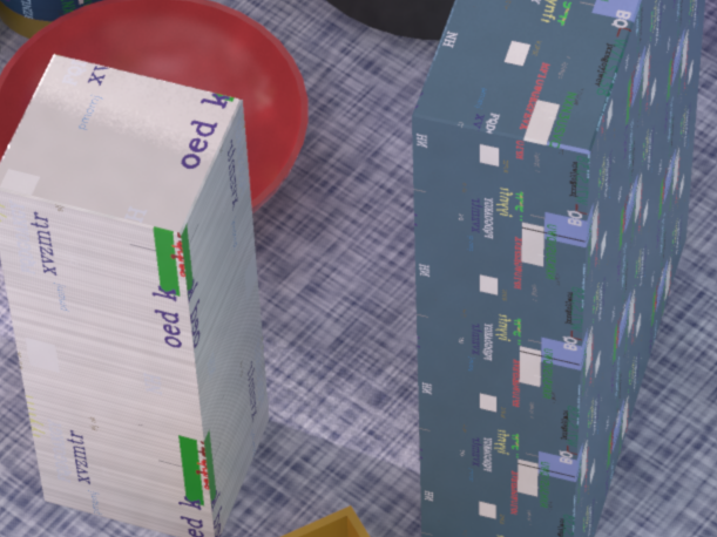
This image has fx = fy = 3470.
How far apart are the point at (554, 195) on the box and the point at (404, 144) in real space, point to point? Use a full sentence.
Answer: Measured point to point, the point at (554, 195) on the box and the point at (404, 144) are 354 millimetres apart.
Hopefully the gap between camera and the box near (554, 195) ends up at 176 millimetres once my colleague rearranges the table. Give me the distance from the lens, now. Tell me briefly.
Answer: The box near (554, 195) is at a depth of 1143 millimetres.
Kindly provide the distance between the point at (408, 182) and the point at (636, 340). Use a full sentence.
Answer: The segment joining the point at (408, 182) and the point at (636, 340) has a length of 160 millimetres.
